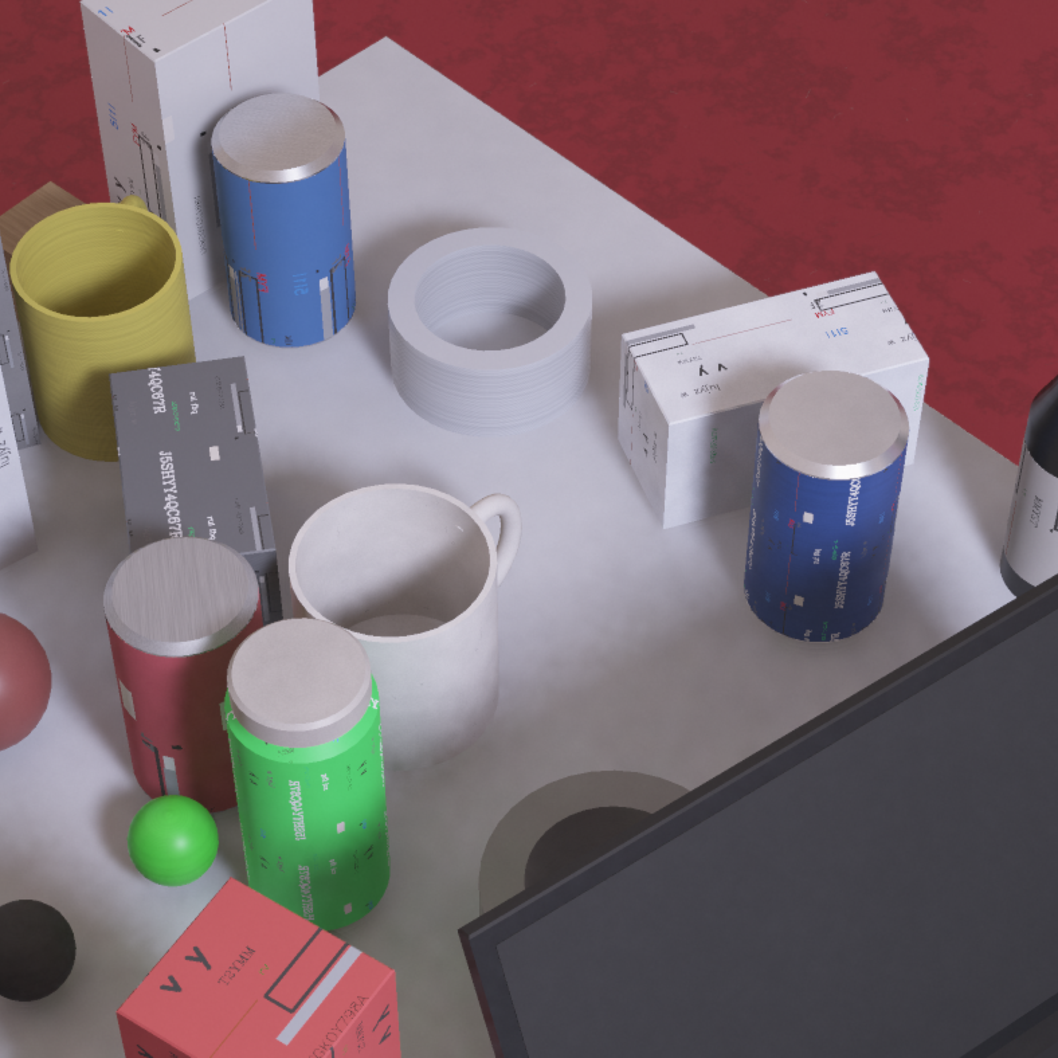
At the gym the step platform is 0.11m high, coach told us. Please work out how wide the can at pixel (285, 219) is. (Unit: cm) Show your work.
Depth: about 138.1 cm
Edge pixels: (220, 226), (350, 214)
Size in the image = sqrt((350 - 220)^2 + (226 - 214)^2) = 131 px
Focal length: about 2770 px
Real size = depth * size in the image / focal length = 138.1 * 131 / 2770 = 6.5 cm
